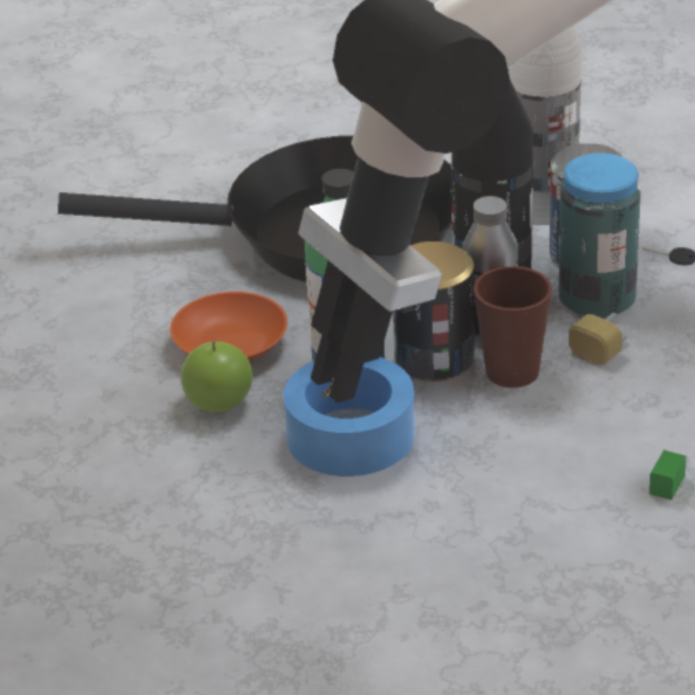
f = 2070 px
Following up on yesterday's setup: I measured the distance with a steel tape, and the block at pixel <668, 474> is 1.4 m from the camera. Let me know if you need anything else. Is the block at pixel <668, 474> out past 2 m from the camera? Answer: no
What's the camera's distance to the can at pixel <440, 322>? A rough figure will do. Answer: 1.5 m
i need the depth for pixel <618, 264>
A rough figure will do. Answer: 1.6 m
